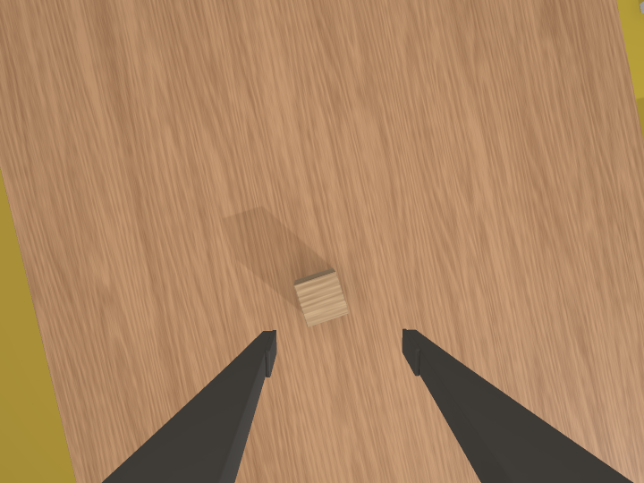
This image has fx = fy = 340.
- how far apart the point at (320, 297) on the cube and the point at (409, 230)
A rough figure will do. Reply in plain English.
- It's about 5 inches.
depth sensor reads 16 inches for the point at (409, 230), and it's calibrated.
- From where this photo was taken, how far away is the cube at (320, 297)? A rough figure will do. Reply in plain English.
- 14 inches.
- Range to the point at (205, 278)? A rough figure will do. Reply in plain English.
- The depth is 16 inches.
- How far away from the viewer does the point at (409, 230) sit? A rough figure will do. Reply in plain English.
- The depth is 16 inches.
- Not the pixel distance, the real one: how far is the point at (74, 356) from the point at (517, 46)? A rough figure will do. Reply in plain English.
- 25 inches
